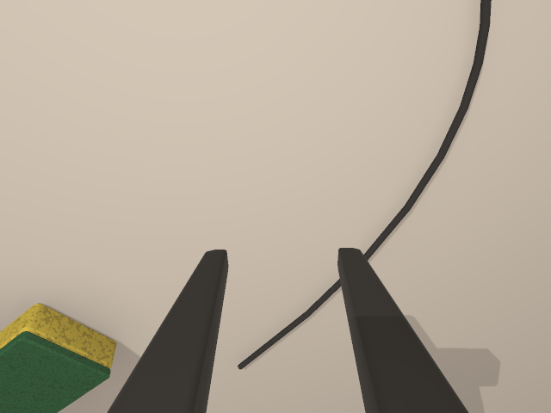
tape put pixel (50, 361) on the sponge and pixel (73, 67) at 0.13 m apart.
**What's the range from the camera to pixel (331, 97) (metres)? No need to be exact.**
About 0.15 m.

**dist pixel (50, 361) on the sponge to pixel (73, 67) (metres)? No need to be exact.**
0.13 m.

